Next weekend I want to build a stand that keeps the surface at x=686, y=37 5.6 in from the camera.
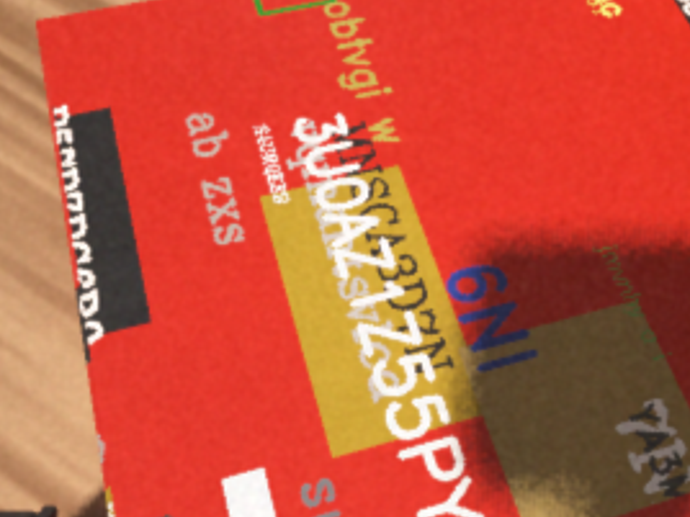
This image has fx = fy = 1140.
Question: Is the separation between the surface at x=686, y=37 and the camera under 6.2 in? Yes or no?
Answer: no

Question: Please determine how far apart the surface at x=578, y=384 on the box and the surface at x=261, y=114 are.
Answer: 2.6 in

